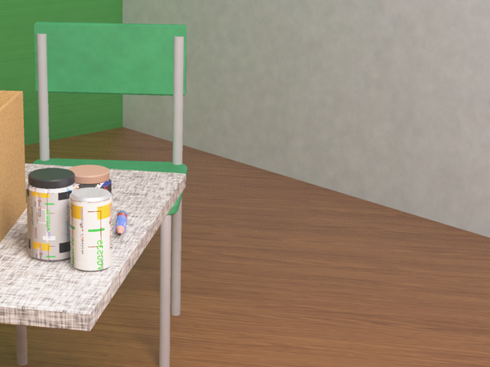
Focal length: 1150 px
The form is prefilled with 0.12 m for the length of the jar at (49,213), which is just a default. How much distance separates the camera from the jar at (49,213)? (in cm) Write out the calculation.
Actual size ≈ 15.0 cm
Edge pixels: (51, 168), (51, 261)
Size in pixels = 261 − 168 = 93 px
Distance from the camera = focal length × actual size / size in pixels = 1150 × 15.0 / 93 = 185.5 cm
